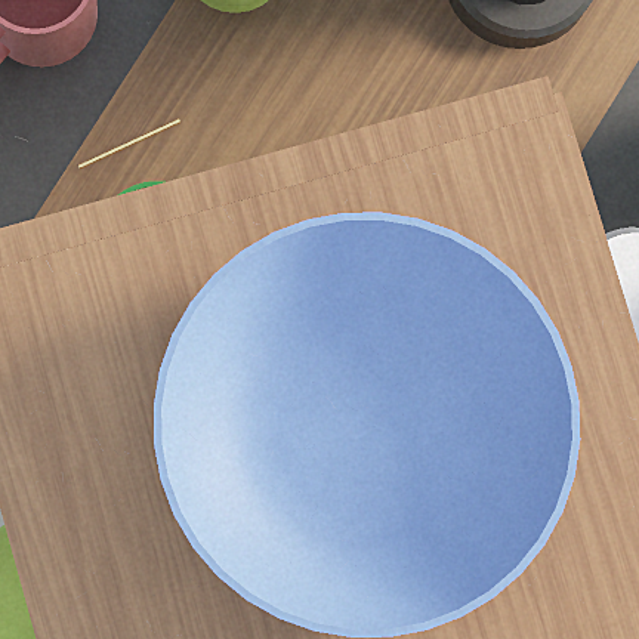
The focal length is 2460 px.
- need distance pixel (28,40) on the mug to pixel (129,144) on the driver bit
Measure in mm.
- About 98 mm, straight-line.
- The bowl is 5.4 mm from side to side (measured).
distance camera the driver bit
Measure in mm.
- Around 1496 mm.
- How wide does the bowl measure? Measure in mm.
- It looks closer to 161 mm, so I'd double-check that 5.4 mm.
